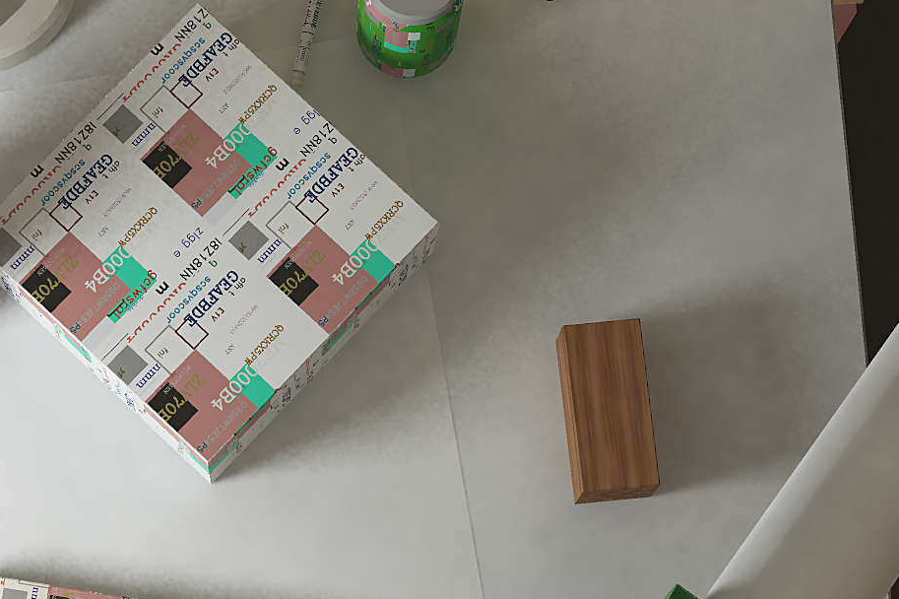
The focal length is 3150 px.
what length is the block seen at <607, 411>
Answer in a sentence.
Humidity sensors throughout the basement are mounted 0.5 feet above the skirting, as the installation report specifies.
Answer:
It's about 0.4 feet long.
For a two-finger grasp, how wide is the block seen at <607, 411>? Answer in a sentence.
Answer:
I'd put it at 0.2 feet.
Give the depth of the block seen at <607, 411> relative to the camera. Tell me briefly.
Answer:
About 6.4 feet.
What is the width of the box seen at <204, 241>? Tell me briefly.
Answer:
roughly 0.7 feet
